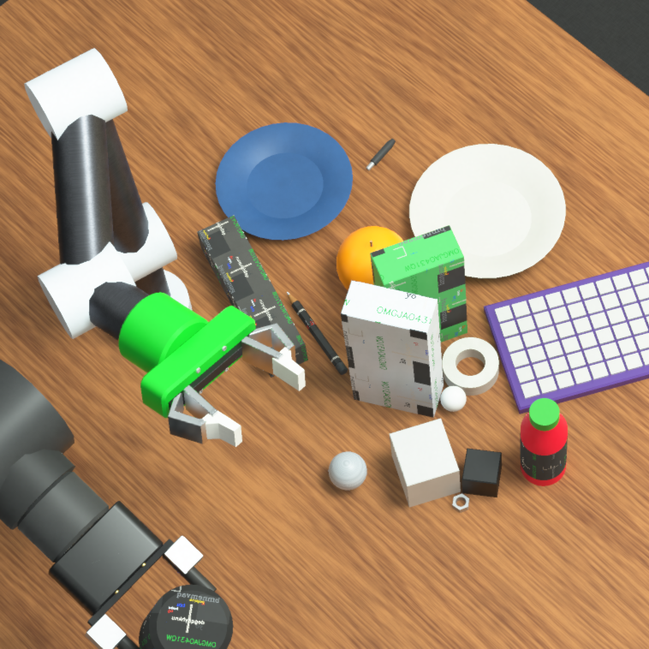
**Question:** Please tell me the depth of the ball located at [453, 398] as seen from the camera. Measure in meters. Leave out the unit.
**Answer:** 2.3

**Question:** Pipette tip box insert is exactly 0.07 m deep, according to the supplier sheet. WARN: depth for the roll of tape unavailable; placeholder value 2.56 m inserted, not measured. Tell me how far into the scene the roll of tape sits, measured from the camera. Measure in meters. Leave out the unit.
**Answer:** 2.34

